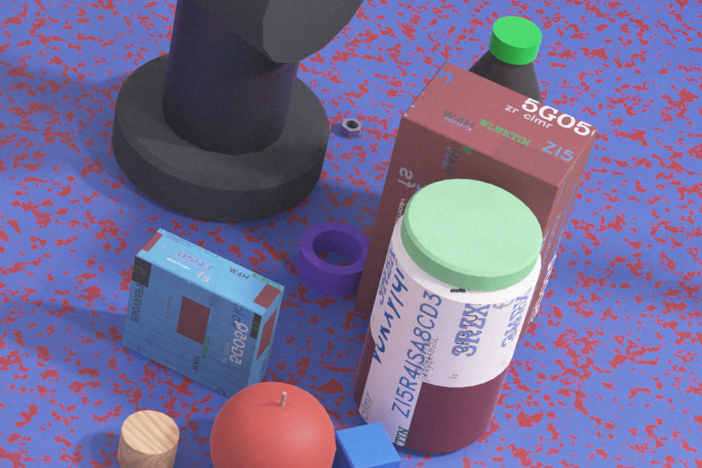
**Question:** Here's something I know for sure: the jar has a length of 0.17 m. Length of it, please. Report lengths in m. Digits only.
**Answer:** 0.17

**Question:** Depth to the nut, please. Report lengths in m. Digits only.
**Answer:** 1.6

